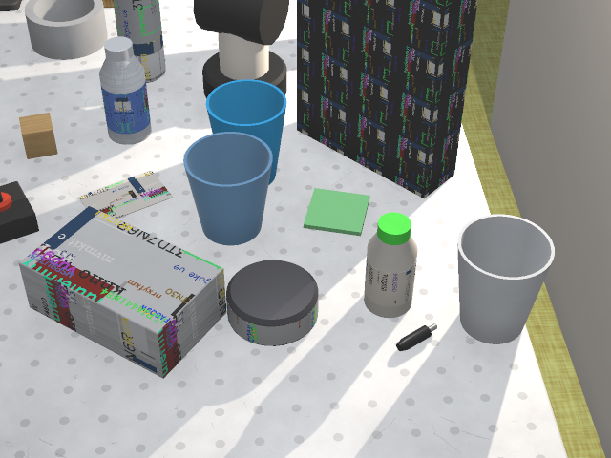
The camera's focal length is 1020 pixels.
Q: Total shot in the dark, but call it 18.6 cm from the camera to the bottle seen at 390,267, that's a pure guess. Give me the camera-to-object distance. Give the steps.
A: Physical size ~ 4.4 cm
Edge pixels: (366, 263), (415, 267)
Size in the image = sqrt((415 - 366)**2 + (267 - 263)**2) = 49 px
Distance from the camera = focal length * physical size / size in the image = 1020 * 4.4 / 49 = 91.6 cm
